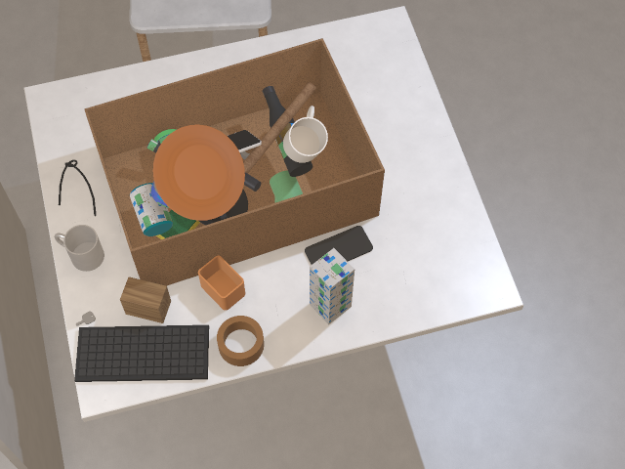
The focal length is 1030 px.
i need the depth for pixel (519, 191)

3.44 meters

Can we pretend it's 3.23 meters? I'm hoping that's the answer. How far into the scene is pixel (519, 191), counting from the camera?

3.44 meters

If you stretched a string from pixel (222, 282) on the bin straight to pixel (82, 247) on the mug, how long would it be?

0.35 meters

